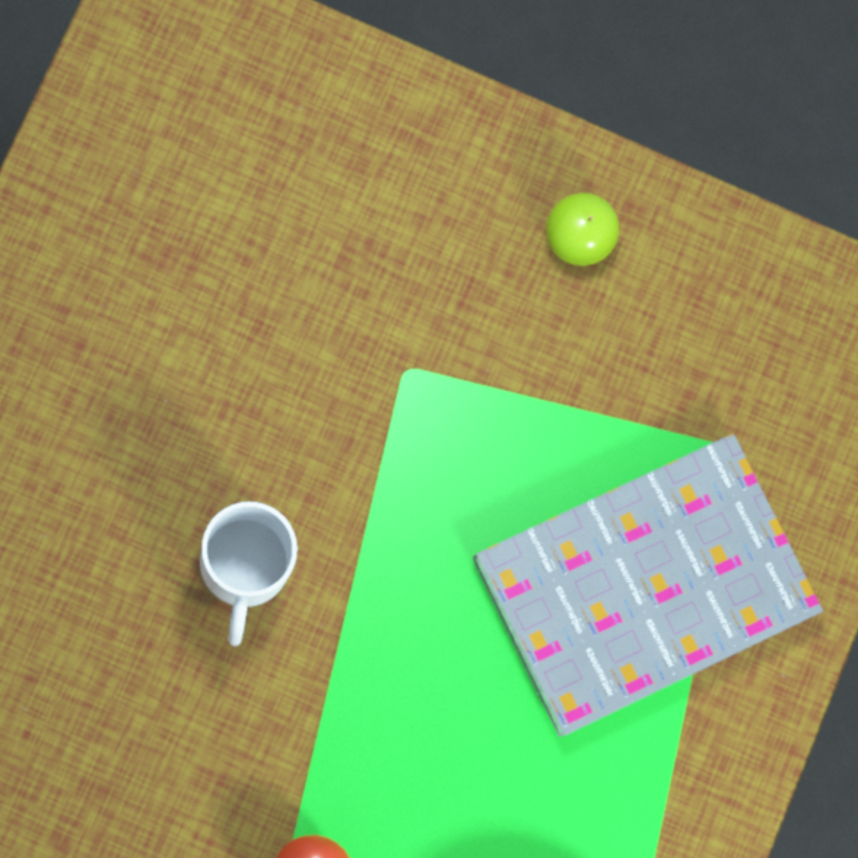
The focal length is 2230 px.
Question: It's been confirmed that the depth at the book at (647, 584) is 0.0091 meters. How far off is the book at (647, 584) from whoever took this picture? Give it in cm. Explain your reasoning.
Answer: 0.0091 meters can't be right, so I'll go by the picture.
Physical size ≈ 16.2 cm
Opposite edges: (604, 495), (691, 675)
Size in pixels = √((691 - 604)² + (675 - 495)²) = 200 px
Depth = focal length · physical size / size in pixels = 2230 · 16.2 / 200 = 180.6 cm
